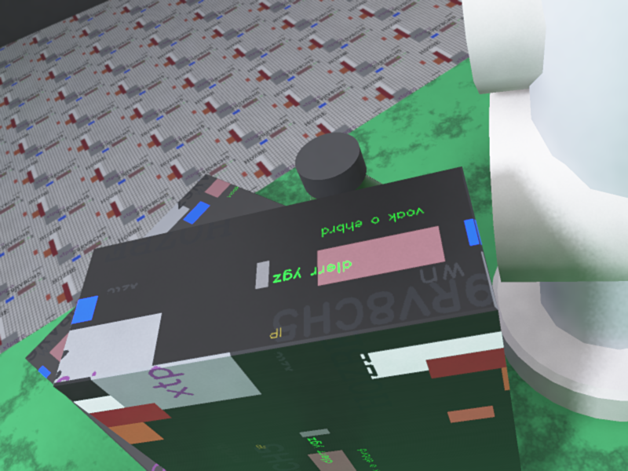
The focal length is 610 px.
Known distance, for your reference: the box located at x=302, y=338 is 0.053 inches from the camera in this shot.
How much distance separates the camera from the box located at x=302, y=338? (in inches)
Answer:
I think there's been a mix-up: it looks like 7.3 inches, not 0.053 inches.
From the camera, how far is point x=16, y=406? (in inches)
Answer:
About 19.4 inches.
